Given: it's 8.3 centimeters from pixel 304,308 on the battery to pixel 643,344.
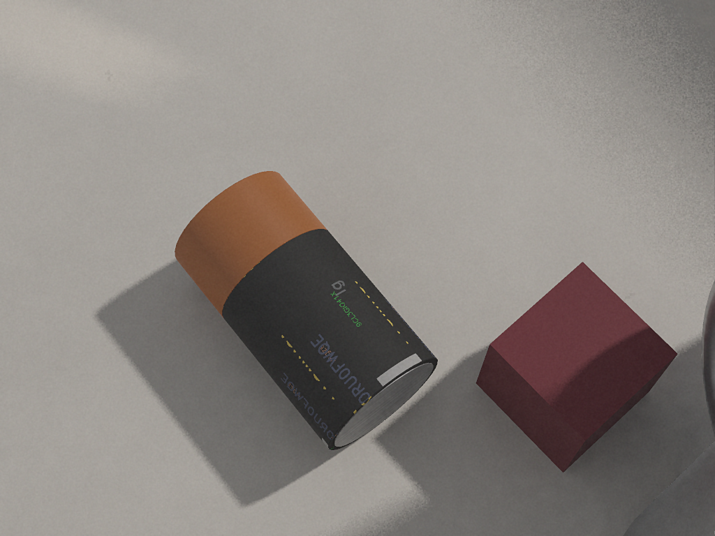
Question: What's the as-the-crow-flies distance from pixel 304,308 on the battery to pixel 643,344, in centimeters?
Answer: Taking depth into account, pixel 304,308 on the battery and pixel 643,344 are 8.3 centimeters apart.

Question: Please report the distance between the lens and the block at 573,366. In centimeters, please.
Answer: The block at 573,366 is at a depth of 34 centimeters.

